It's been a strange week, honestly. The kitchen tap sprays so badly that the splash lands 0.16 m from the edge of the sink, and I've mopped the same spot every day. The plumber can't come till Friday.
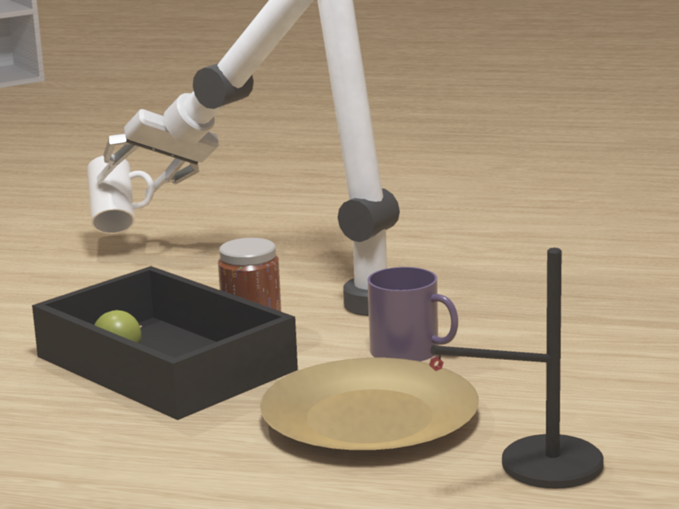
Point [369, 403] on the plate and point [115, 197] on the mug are 0.69 m apart.
